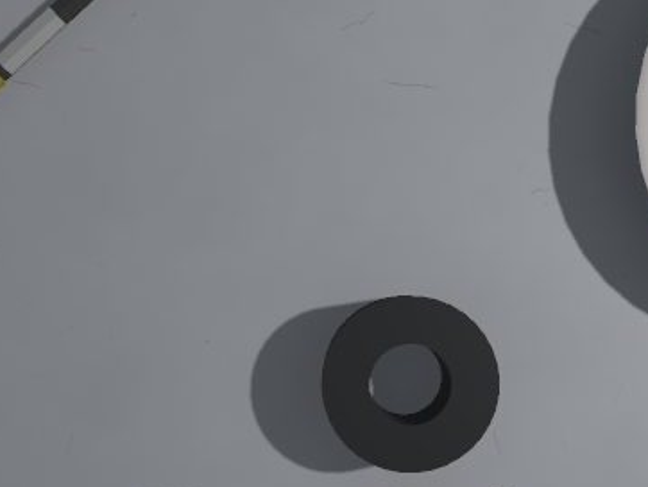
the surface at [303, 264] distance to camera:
22 centimeters.
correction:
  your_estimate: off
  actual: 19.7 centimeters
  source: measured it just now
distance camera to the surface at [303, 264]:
19.7 centimeters.
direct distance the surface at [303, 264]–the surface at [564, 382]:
10.9 centimeters.
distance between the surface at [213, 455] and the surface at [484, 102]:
16.8 centimeters.
